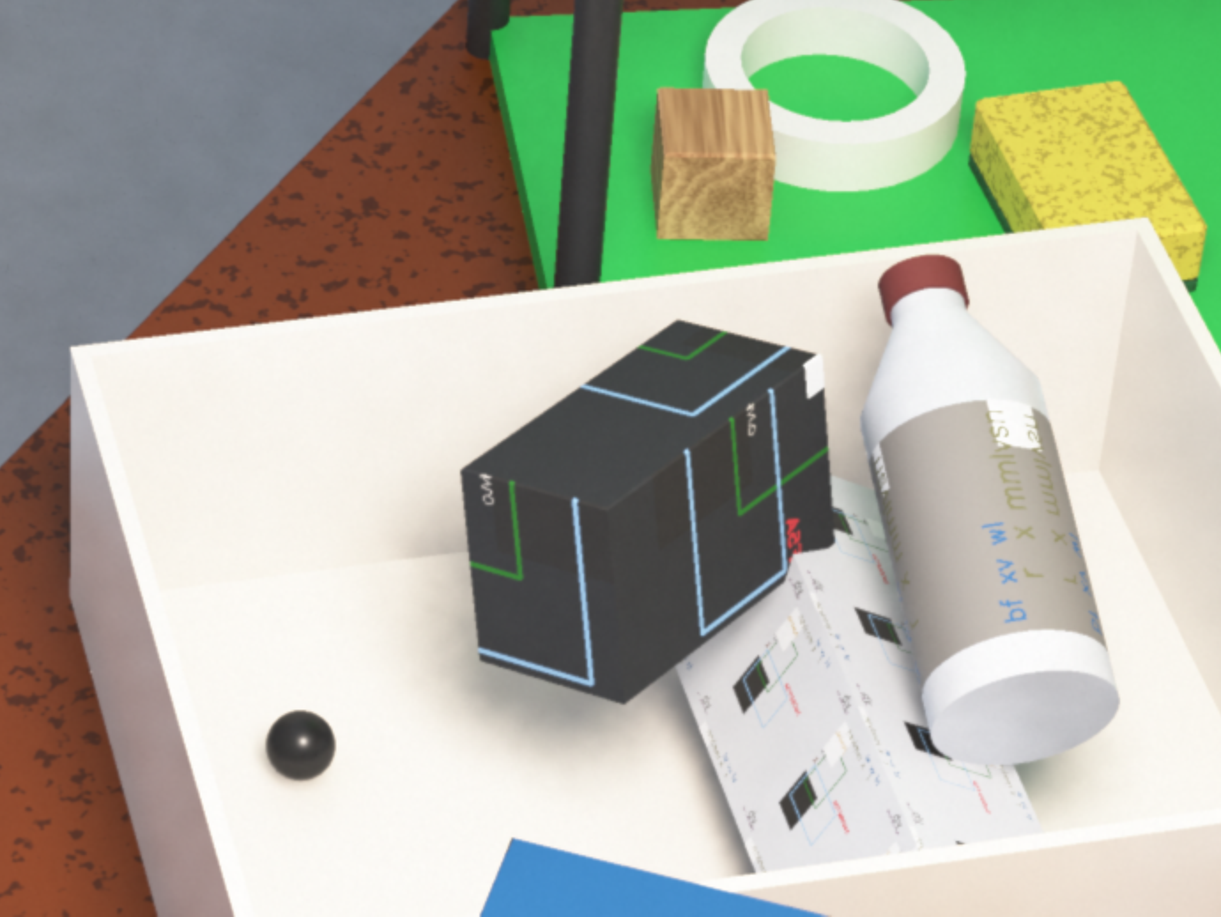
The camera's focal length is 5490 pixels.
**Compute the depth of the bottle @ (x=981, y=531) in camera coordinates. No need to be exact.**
1.8 metres

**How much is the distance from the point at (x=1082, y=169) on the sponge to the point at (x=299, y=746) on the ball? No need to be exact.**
0.4 metres

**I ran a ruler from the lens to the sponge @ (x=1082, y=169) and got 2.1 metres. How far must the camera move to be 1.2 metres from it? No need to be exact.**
0.9 metres

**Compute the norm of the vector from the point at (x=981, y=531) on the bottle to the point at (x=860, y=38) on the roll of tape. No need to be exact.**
0.4 metres

